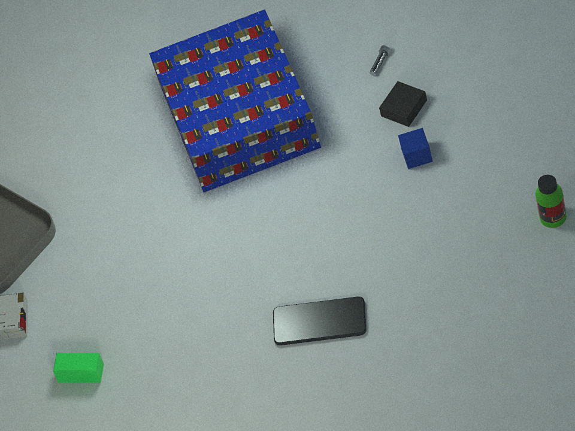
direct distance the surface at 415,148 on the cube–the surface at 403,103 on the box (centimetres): 11
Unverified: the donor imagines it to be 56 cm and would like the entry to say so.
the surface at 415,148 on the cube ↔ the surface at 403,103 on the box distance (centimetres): 11
